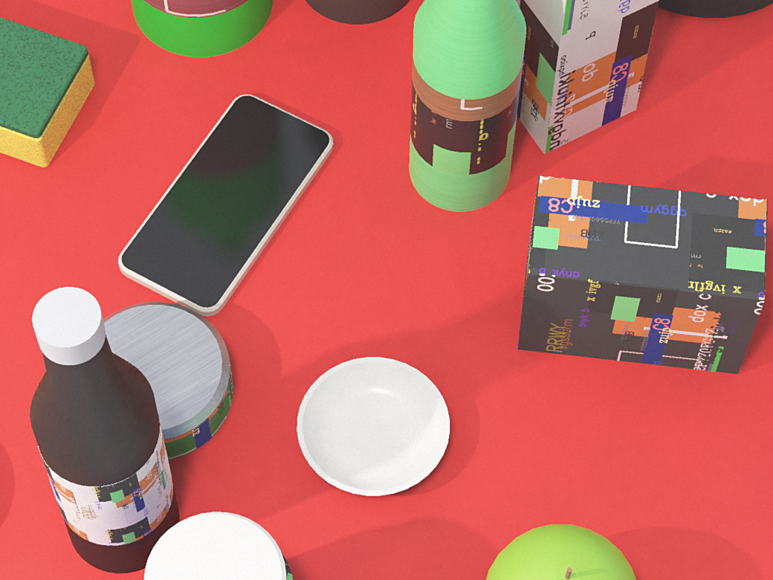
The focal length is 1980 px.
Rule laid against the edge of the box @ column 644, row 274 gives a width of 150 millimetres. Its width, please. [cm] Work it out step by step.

Actual size = 15.0 cm, as given
So the width is 15.0 cm.
